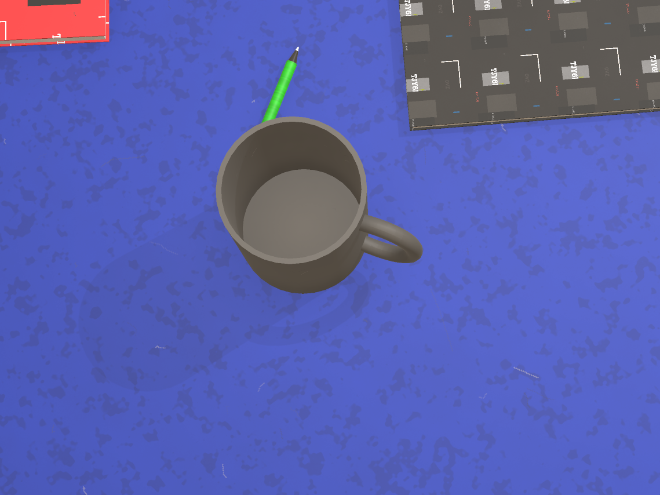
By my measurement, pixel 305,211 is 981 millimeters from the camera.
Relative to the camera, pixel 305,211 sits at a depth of 981 millimeters.
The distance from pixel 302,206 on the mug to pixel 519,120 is 191 millimeters.
